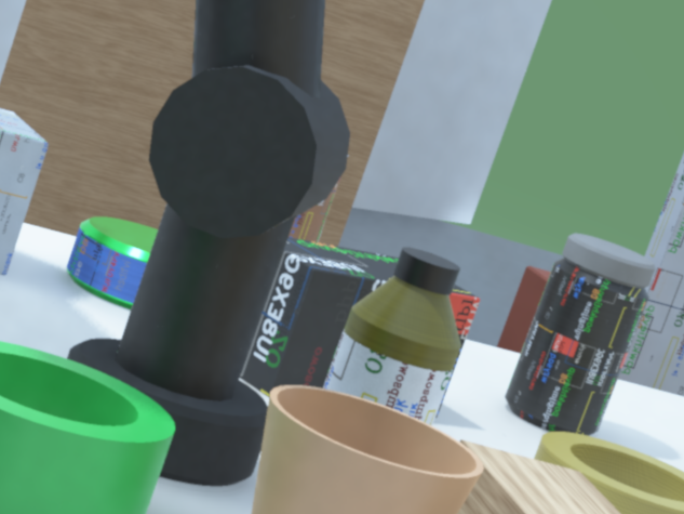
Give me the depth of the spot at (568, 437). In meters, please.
1.29
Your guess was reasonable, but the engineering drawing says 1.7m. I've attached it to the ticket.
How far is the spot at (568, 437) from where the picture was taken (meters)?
1.7
